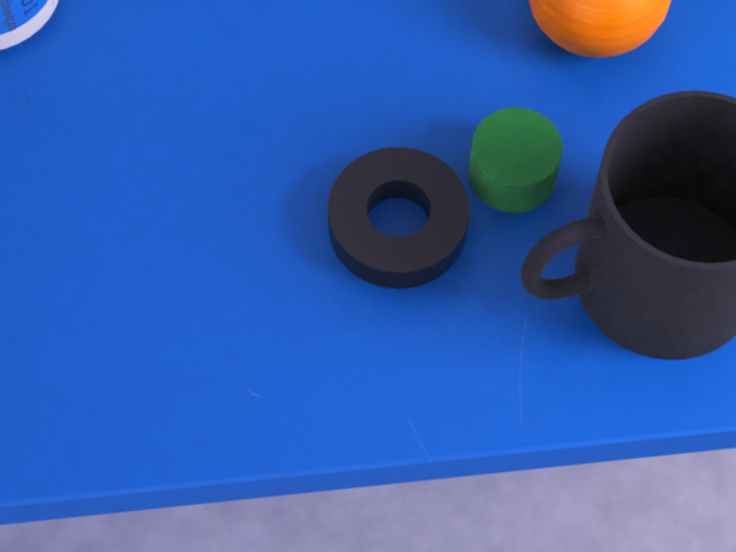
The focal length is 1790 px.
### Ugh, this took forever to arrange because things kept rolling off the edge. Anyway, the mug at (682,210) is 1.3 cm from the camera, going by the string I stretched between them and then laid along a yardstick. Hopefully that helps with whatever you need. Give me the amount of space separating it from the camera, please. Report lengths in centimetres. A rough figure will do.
1.3 cm can't be right. It looks like about 91 cm.

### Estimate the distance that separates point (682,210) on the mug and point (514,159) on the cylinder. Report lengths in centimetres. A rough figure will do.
The distance is about 9 cm.

